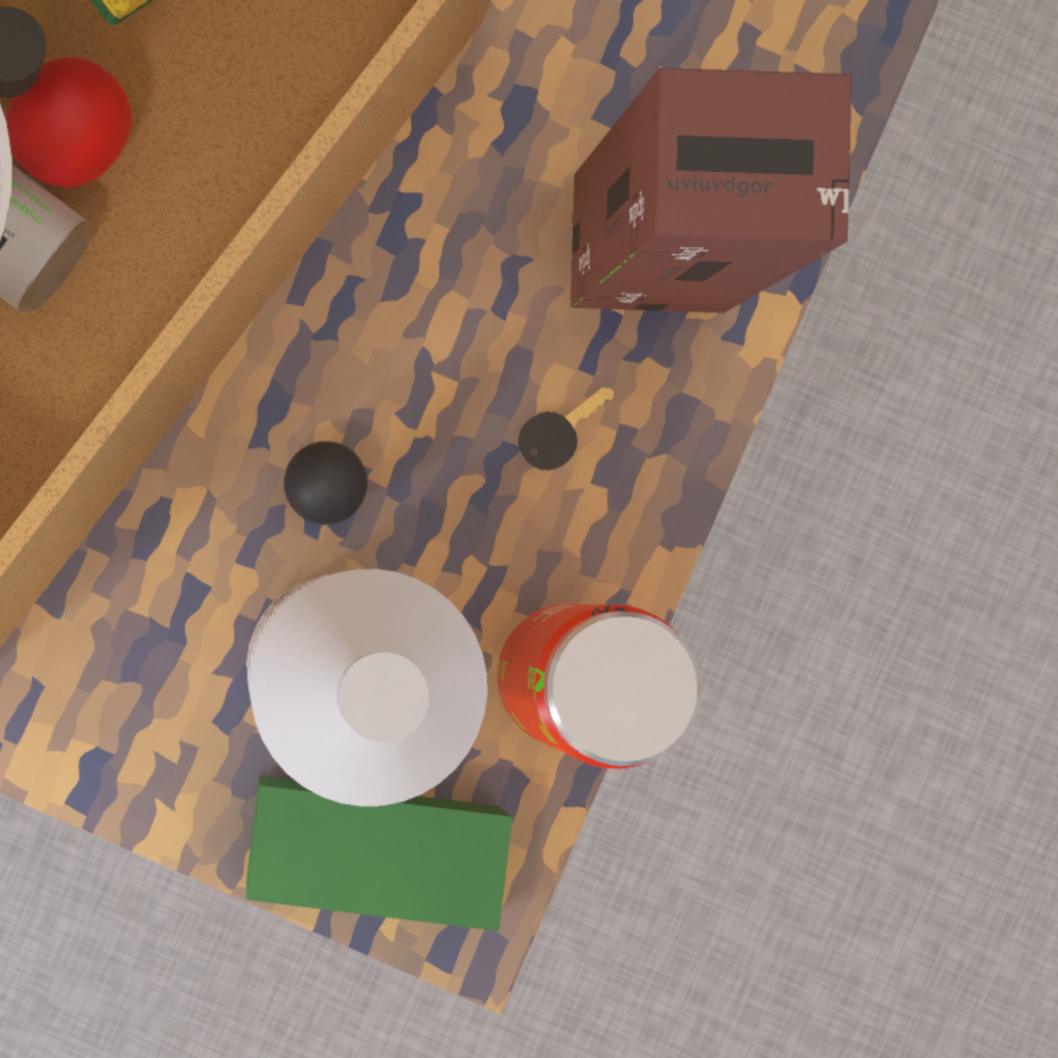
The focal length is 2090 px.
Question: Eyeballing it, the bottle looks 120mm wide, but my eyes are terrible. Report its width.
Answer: 86mm

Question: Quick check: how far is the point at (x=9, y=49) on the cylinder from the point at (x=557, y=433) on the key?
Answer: 315mm

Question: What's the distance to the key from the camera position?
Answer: 1008mm

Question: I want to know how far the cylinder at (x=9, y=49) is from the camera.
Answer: 930mm

